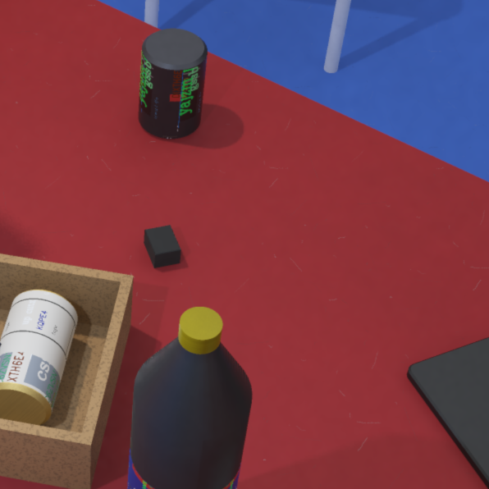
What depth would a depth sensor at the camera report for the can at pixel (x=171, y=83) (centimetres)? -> 141 cm
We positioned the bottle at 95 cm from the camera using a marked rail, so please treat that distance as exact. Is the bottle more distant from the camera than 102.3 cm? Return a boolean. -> False
